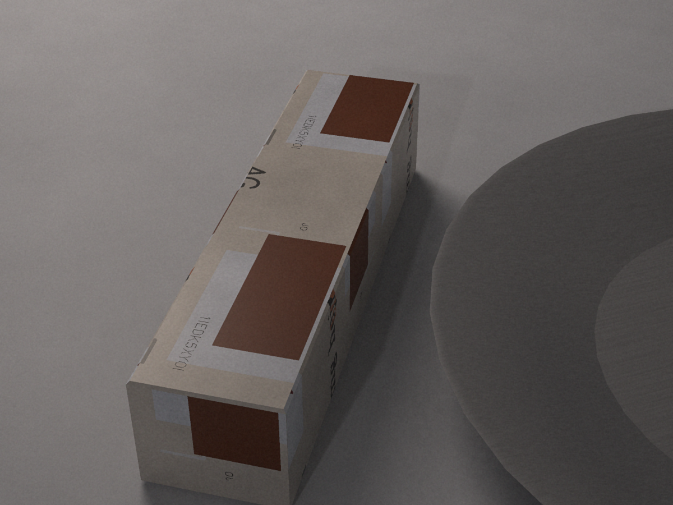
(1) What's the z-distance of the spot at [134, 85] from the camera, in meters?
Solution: 0.482 m.
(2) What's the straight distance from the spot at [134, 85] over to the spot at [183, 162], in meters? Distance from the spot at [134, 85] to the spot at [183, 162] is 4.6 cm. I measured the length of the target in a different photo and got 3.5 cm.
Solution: 0.046 m.
